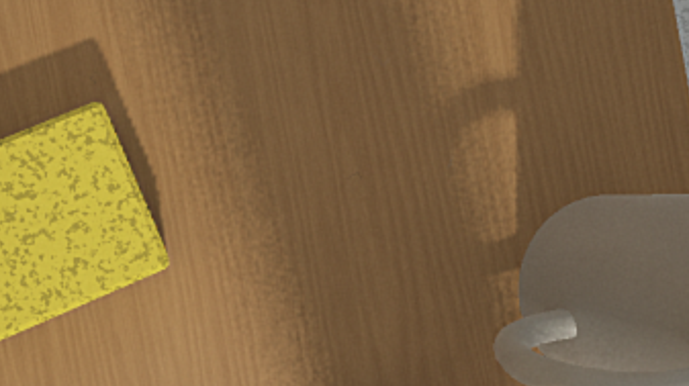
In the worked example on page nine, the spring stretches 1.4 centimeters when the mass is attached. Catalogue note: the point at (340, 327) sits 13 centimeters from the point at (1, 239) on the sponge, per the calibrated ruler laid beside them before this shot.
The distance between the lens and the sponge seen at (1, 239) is 19 centimeters.
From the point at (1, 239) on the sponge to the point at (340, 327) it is 13 centimeters.
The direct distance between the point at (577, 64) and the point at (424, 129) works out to 7 centimeters.
